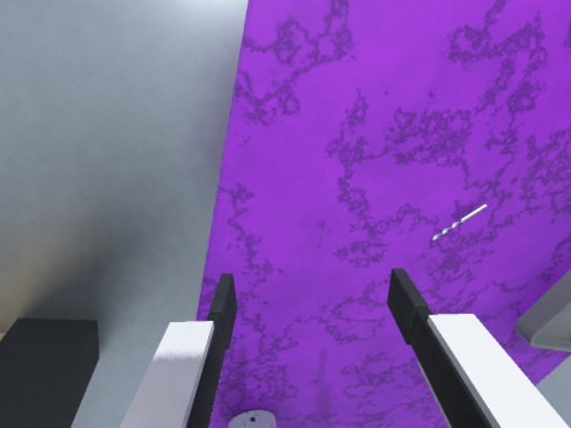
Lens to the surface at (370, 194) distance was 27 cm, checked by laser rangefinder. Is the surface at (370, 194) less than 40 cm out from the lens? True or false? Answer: true
